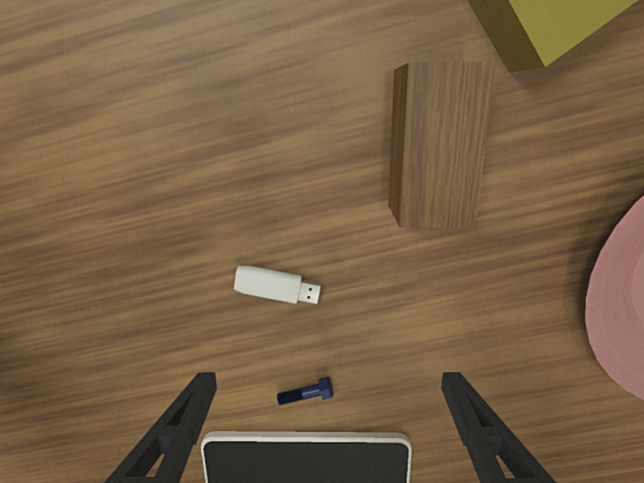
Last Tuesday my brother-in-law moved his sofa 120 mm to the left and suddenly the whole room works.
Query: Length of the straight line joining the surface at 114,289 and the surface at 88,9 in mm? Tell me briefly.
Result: Roughly 153 mm.
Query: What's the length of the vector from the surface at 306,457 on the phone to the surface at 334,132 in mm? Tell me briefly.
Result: Estimated: 216 mm.
